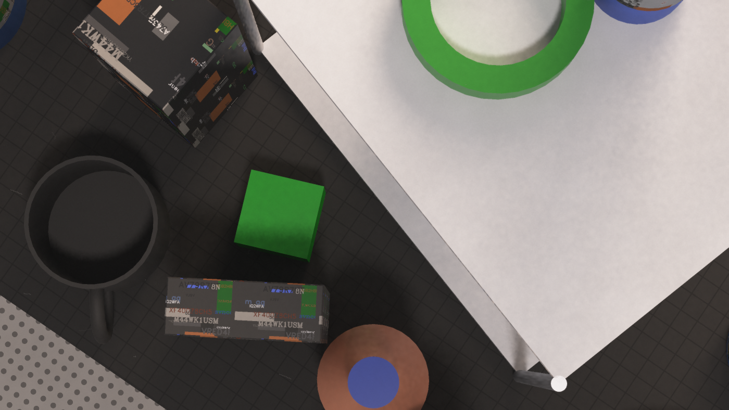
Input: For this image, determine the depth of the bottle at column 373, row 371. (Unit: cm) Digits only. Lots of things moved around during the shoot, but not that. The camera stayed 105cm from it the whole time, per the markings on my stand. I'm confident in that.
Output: 105
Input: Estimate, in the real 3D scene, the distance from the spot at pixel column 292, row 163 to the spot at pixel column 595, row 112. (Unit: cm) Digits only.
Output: 32.5
